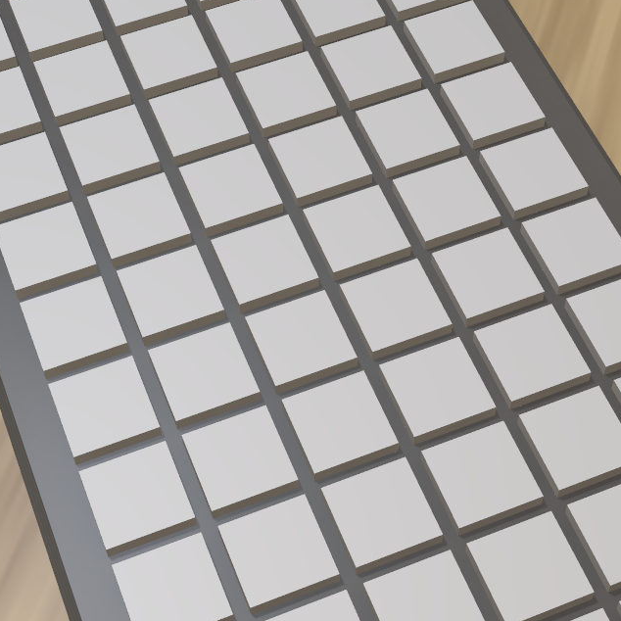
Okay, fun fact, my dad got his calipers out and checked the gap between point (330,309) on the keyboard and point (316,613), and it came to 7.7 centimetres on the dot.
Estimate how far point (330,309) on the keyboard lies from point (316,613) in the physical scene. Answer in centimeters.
It comes to 7.7 centimetres.
